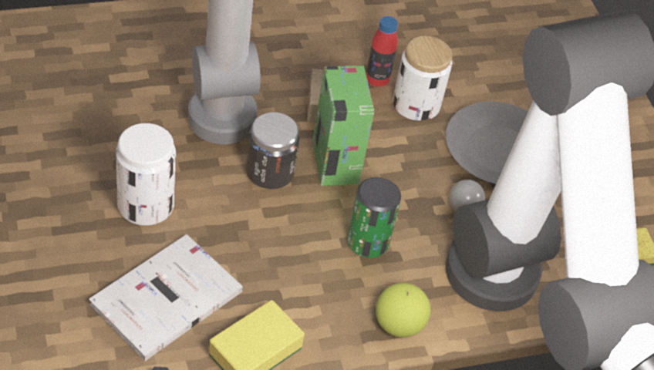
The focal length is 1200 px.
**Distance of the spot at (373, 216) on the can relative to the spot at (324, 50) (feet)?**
Somewhere around 1.5 ft.

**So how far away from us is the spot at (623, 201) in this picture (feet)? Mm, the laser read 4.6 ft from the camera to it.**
No need to estimate: it's 4.6 ft.

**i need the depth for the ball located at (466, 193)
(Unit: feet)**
6.1 ft.

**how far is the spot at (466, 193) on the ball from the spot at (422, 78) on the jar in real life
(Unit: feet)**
I get 0.7 ft.

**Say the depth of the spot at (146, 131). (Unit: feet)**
The depth is 5.7 ft.

